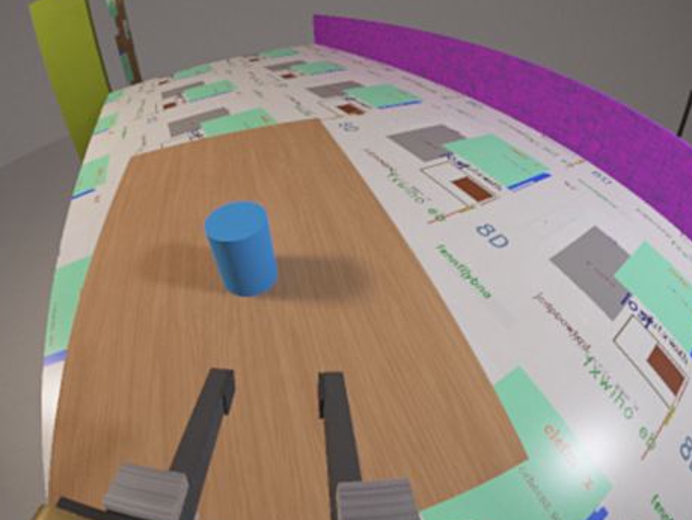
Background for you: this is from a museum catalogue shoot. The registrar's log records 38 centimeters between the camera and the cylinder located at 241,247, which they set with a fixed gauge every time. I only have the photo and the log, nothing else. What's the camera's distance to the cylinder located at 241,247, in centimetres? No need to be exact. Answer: Depth: 38 centimeters.
